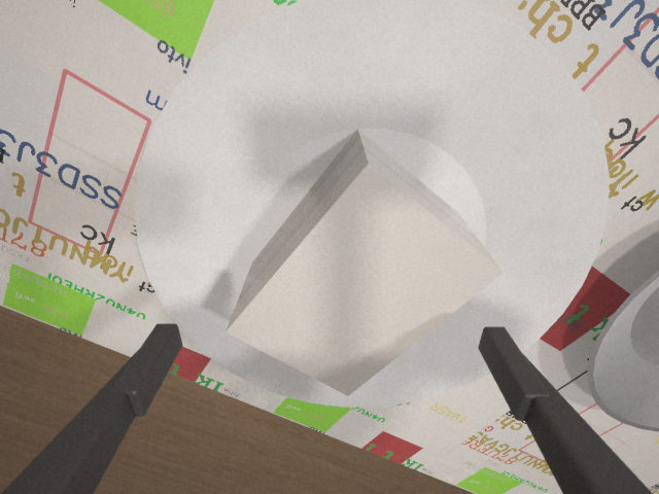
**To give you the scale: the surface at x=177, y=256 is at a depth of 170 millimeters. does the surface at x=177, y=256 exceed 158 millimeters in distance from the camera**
Yes.

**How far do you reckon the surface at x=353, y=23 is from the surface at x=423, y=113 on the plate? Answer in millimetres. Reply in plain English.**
The vector from the surface at x=423, y=113 on the plate to the surface at x=353, y=23 has a length of 44 millimeters.

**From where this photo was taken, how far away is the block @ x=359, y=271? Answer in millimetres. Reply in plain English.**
The range from the camera to the block @ x=359, y=271 is 123 millimeters.

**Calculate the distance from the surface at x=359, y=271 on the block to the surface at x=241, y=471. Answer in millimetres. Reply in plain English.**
Between the surface at x=359, y=271 on the block and the surface at x=241, y=471, the distance is 2183 millimeters.

